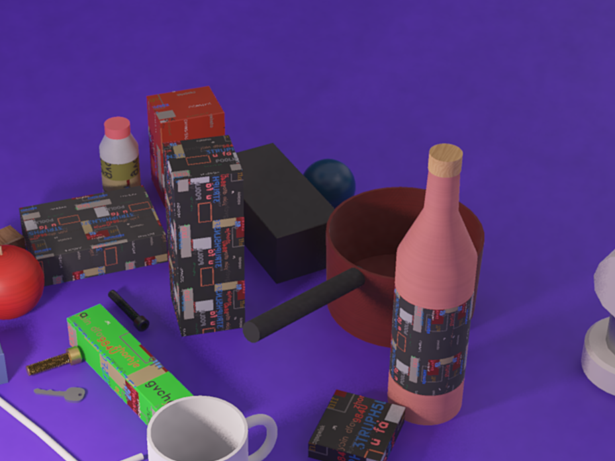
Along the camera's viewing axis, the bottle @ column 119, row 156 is 1.7 m out.
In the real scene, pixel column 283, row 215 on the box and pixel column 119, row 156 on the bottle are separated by 0.2 m, point to point.
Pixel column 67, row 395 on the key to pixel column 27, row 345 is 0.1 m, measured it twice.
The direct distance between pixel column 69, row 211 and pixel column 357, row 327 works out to 0.4 m.
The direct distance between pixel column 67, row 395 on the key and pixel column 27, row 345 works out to 0.1 m.
